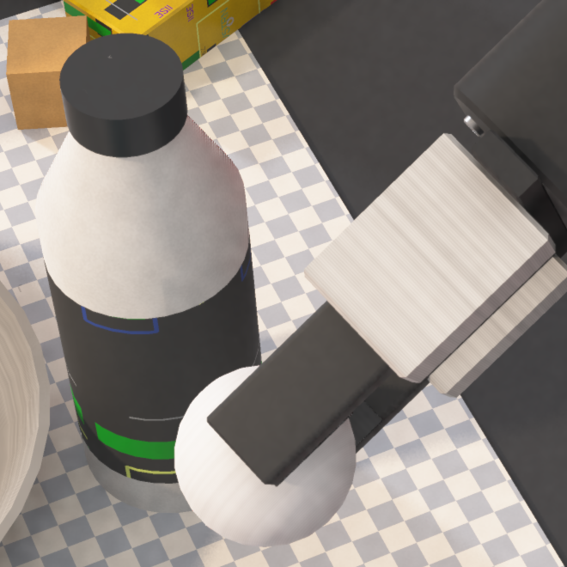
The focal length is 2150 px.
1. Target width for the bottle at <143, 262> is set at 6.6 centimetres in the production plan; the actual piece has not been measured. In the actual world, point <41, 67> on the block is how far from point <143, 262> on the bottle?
about 18.3 centimetres
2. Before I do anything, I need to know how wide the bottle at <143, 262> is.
about 5.3 centimetres
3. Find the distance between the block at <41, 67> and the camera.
about 70.1 centimetres
